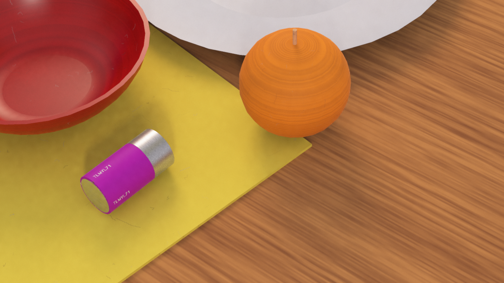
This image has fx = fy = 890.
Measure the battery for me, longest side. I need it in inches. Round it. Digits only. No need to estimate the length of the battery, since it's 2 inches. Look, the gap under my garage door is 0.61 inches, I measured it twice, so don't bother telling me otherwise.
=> 2
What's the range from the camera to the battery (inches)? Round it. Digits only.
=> 18
